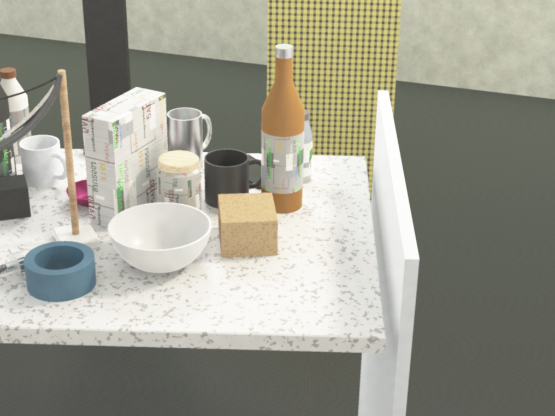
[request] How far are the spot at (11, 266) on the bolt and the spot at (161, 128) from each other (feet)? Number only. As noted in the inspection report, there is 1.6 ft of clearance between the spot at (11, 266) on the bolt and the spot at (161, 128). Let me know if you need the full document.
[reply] 1.6
